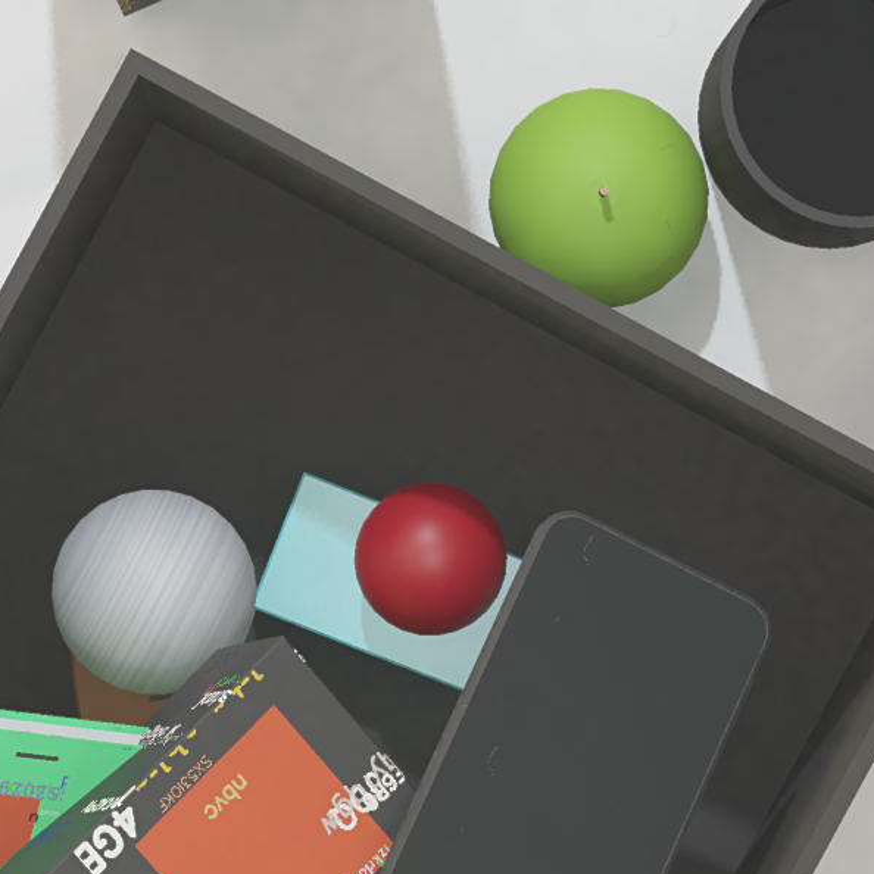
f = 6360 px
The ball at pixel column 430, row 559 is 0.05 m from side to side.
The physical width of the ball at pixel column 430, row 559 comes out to 0.05 m.
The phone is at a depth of 2.01 m.
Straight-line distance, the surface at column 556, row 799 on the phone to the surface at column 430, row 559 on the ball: 0.11 m.
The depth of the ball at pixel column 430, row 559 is 2.09 m.
